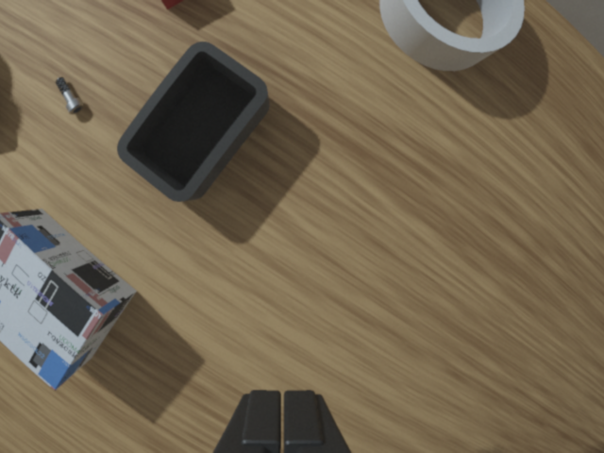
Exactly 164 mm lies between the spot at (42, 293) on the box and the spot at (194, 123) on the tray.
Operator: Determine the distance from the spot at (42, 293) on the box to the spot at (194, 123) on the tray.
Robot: 164 mm
